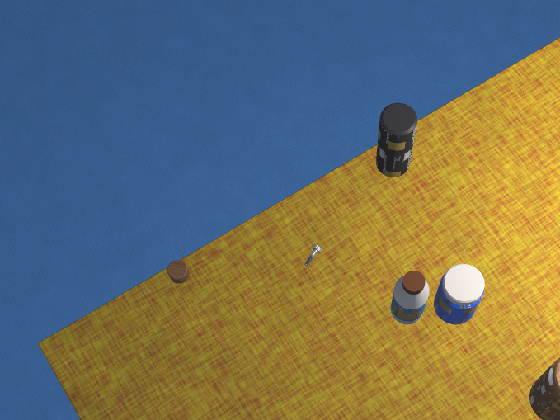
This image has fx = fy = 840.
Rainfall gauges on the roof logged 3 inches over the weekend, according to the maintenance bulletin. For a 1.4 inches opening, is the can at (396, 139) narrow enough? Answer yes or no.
No.
